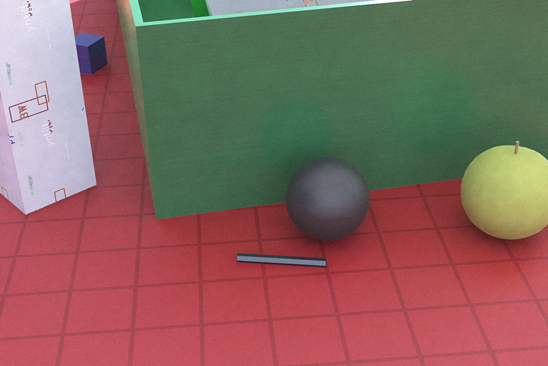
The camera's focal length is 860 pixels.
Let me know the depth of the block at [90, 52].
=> 95.1cm
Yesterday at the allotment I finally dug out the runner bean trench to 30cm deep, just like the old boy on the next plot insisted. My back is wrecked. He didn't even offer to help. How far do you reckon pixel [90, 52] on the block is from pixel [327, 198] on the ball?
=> 42.4cm
